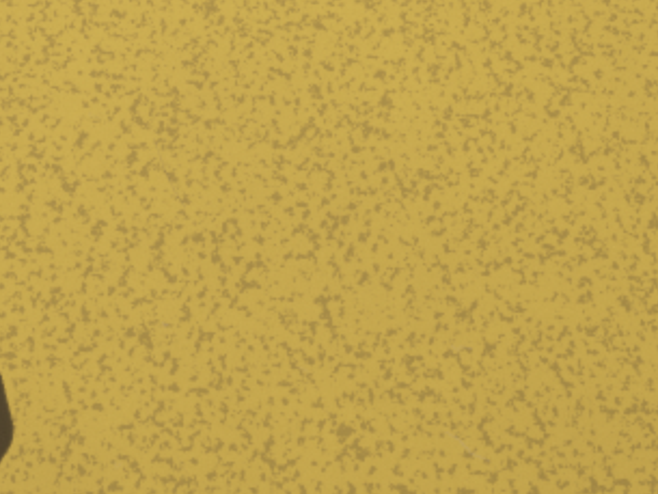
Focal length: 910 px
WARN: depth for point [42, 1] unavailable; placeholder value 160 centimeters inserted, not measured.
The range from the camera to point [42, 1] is 25.5 centimeters.
